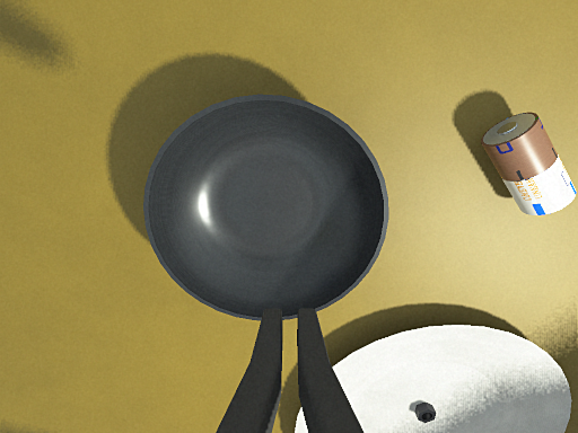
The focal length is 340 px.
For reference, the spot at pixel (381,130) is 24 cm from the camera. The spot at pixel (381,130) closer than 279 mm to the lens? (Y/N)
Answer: Y.
